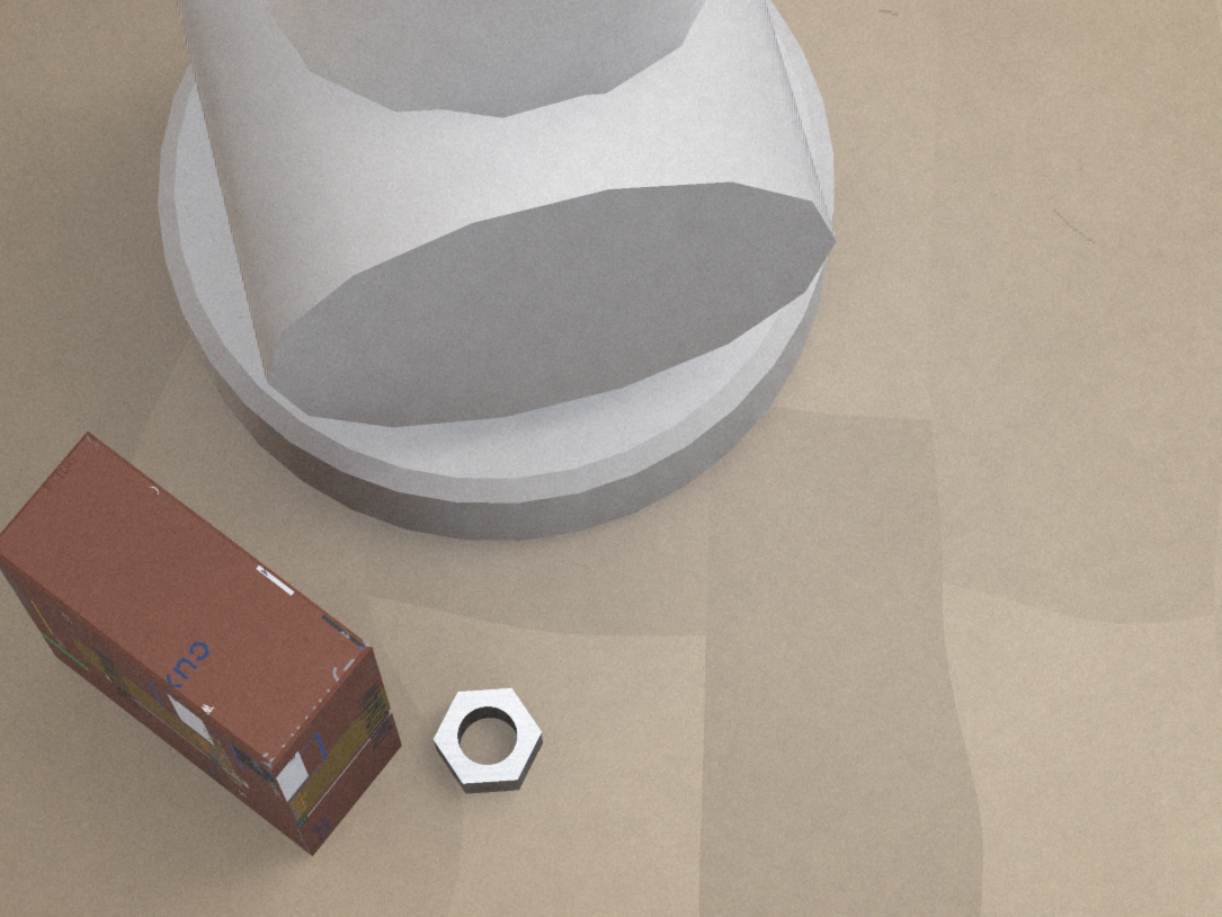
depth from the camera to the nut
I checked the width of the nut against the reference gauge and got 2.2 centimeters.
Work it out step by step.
Physical size = 2.2 cm (from the question)
Edge pixels: (435, 744), (541, 737)
Apparent size = sqrt((541 - 435)^2 + (744 - 737)^2) = 106 px
Focal length ≈ 3570 px
Distance from the camera = focal length * physical size / apparent size = 3570 * 2.2 / 106 = 74.1 cm
